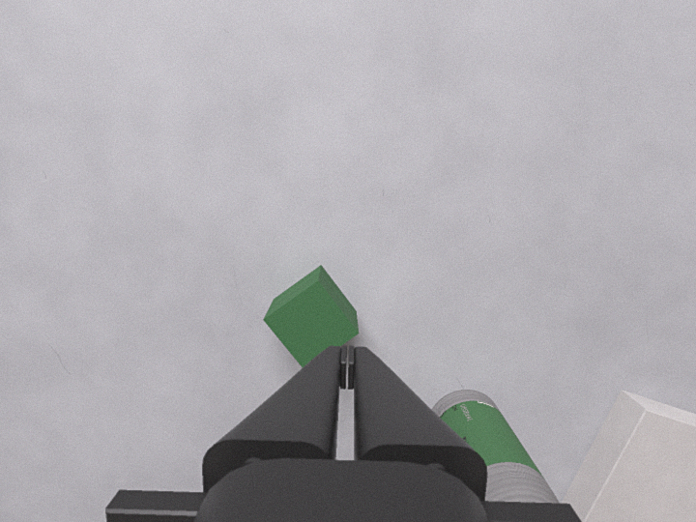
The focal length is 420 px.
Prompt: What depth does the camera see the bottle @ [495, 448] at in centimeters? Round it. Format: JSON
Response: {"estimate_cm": 24}

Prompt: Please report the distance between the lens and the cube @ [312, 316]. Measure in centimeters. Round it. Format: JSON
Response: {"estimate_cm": 24}

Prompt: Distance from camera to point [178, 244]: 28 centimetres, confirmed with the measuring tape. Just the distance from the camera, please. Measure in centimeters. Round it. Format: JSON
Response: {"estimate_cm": 28}

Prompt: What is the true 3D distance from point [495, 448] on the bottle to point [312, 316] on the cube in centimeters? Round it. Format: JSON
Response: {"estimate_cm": 13}

